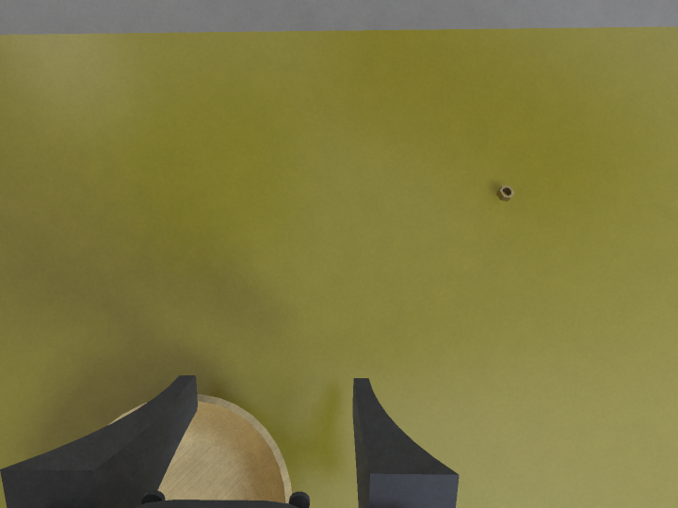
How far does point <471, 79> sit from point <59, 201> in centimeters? 30.7 centimetres
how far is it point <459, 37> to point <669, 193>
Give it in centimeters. 21 centimetres
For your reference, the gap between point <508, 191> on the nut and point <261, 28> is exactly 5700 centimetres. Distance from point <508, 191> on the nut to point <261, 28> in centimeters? I think there's been a mix-up: it looks like 133.8 centimetres, not 5700 centimetres.
